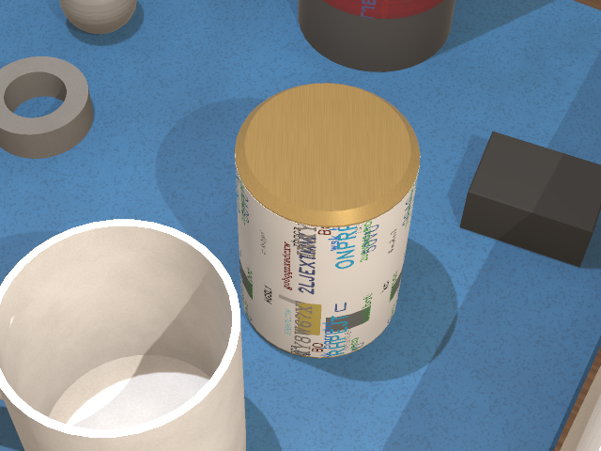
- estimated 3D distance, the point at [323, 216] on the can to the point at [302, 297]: 5.5 centimeters.
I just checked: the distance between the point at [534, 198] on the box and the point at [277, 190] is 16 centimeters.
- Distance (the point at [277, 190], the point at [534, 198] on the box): 16 centimeters.
